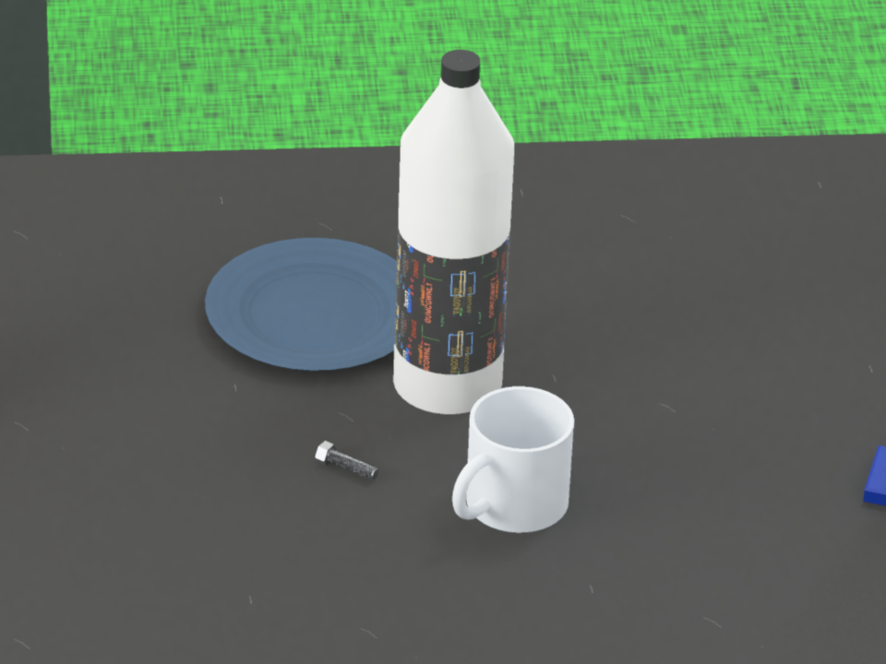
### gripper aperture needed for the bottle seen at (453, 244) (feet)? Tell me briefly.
Somewhere near 0.3 ft.

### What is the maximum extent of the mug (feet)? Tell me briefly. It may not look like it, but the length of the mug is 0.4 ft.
It's 0.4 ft long.

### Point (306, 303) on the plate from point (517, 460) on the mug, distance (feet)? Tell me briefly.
I get 1.2 ft.

